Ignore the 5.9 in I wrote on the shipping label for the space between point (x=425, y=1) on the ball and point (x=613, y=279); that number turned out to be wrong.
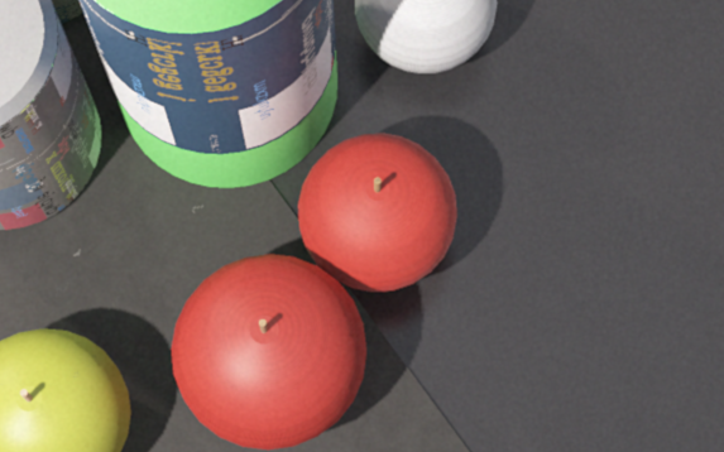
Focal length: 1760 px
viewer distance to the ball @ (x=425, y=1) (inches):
26.3
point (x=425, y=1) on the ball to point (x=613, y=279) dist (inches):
5.2
